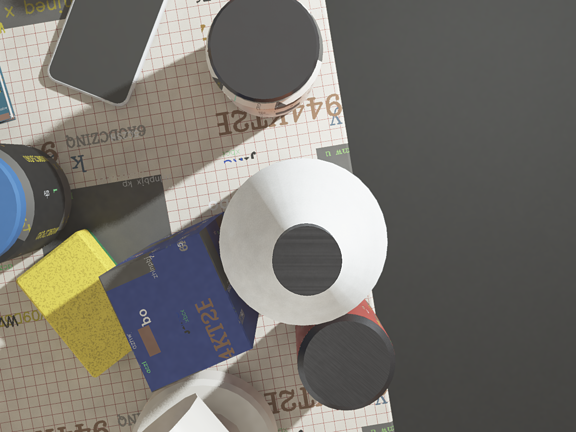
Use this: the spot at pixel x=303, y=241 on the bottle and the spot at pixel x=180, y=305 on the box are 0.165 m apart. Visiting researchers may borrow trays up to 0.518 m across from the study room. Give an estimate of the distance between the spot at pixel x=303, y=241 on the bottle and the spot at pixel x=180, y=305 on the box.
0.165 m.
